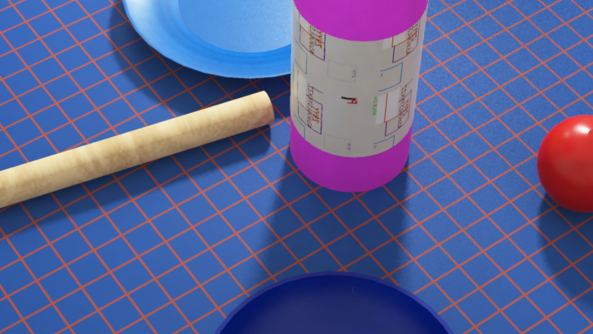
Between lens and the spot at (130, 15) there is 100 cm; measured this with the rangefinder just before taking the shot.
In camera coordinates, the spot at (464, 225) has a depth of 91 cm.
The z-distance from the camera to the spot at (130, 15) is 100 cm.
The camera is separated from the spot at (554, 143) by 88.8 cm.
